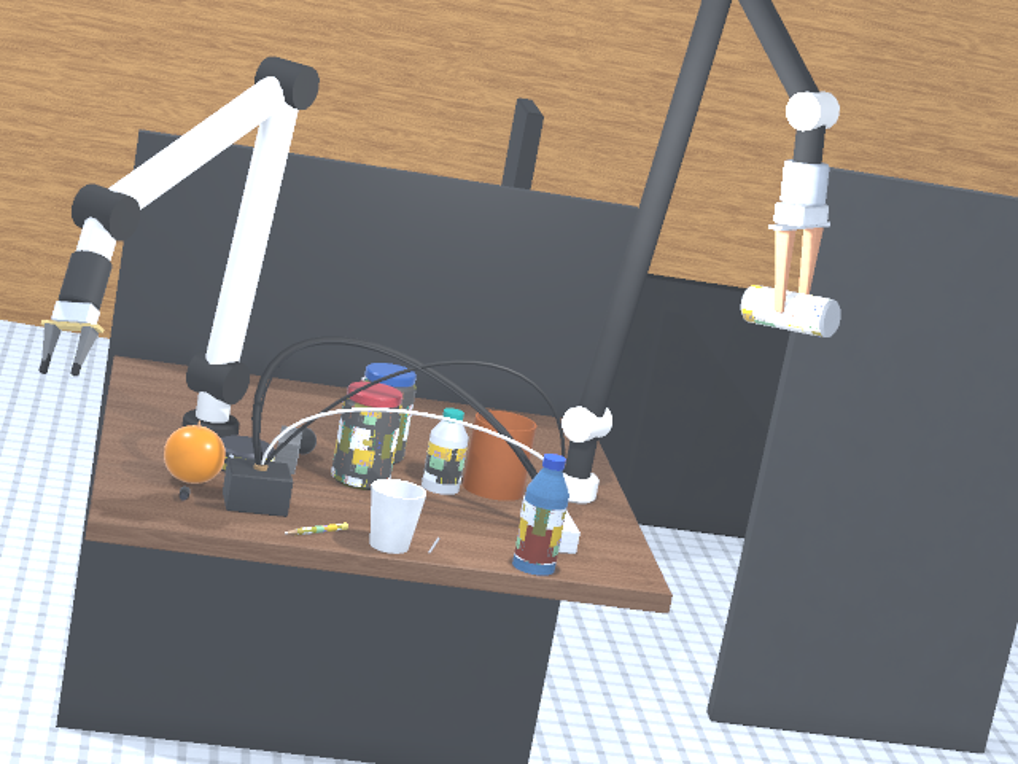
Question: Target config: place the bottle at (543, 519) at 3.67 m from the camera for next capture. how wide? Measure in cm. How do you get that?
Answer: Depth ≈ 313.1 cm
Edge pixels: (524, 510), (563, 518)
Size in the image = √((563 - 524)² + (518 - 510)²) = 40 px
Focal length ≈ 2350 px
Real size = depth × size in the image / focal length = 313.1 × 40 / 2350 = 5.3 cm
